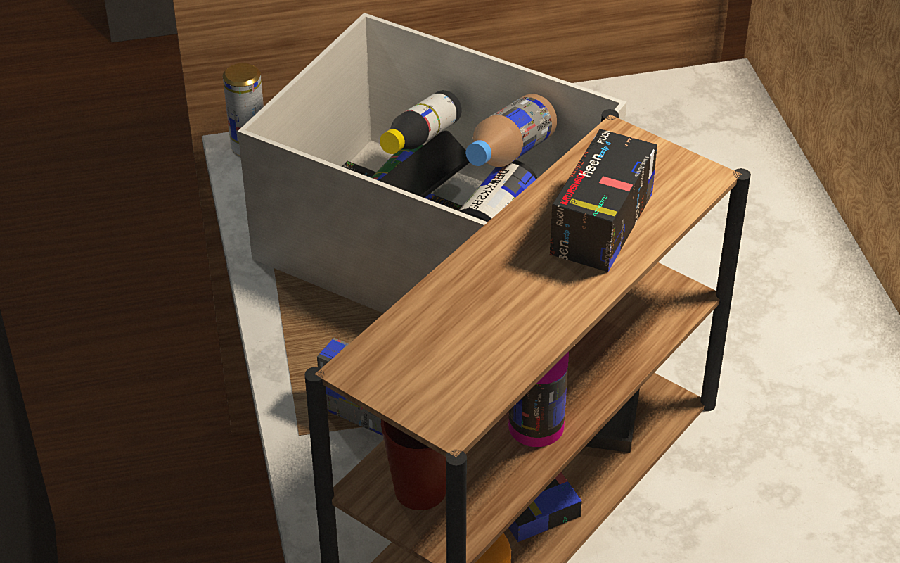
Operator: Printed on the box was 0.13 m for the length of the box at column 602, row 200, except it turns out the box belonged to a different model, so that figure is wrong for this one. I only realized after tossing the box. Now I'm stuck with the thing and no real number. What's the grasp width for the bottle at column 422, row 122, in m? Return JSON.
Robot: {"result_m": 0.05}
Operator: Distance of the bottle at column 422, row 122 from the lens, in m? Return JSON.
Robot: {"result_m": 2.26}
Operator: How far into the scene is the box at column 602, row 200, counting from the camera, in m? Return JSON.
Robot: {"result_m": 1.74}
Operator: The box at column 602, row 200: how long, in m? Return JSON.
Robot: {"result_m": 0.15}
